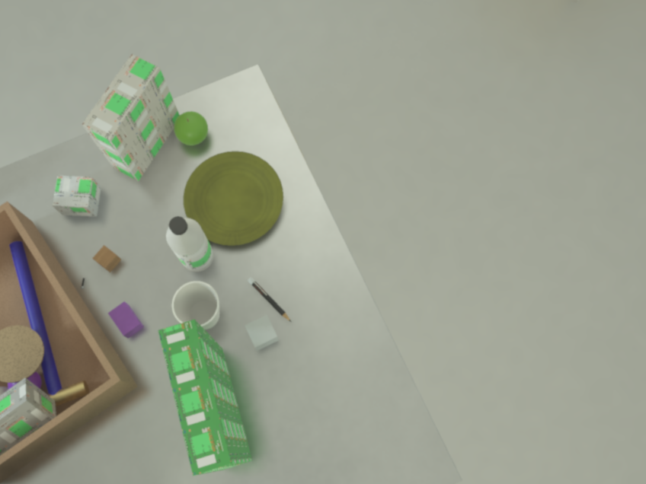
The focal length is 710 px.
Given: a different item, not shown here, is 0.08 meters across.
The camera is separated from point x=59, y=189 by 1.36 meters.
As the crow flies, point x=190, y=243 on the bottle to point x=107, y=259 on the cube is 0.22 meters.
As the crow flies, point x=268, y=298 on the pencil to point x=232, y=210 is 0.2 meters.
